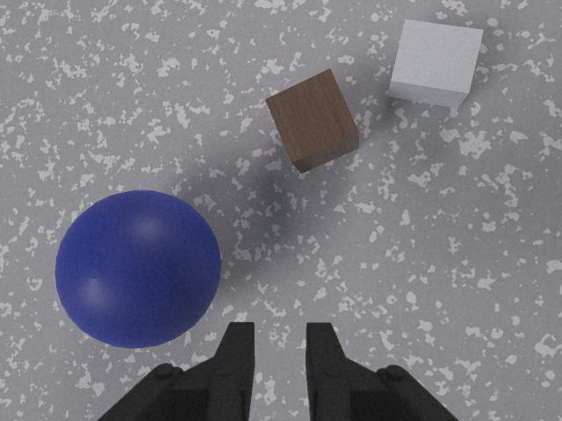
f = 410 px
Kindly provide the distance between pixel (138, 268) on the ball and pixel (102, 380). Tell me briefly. Looks like 4.1 in.
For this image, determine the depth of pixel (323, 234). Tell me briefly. Roughly 7.8 in.
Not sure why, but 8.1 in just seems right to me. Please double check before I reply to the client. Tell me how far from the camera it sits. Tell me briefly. Depth: 7.8 in.
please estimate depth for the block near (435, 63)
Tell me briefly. Roughly 6.8 in.
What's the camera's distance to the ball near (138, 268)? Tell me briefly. Roughly 5.7 in from the viewpoint.
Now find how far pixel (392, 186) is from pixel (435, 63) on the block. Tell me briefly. 2.2 in
